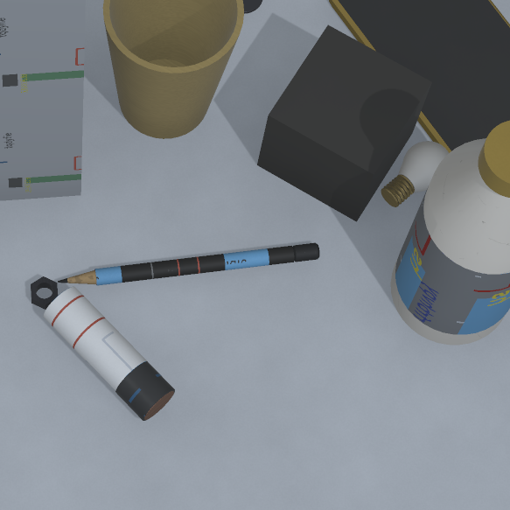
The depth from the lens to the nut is 96 cm.
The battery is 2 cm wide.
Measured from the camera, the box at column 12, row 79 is 82 cm away.
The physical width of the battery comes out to 2 cm.
